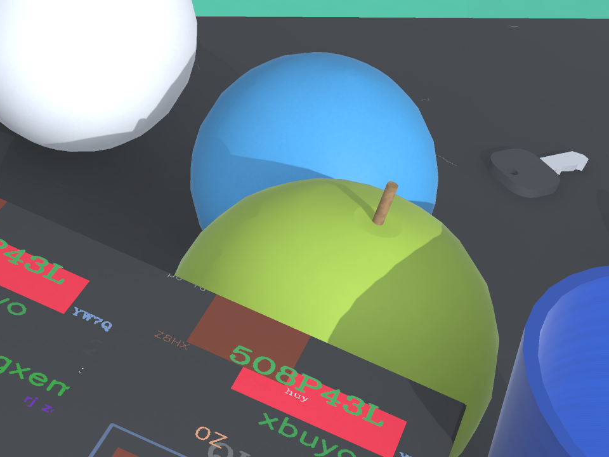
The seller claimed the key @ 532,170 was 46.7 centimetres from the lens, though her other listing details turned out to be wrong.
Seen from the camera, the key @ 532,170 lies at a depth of 53.3 centimetres.
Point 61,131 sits 43.9 centimetres from the camera.
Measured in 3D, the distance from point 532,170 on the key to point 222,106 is 15.2 centimetres.
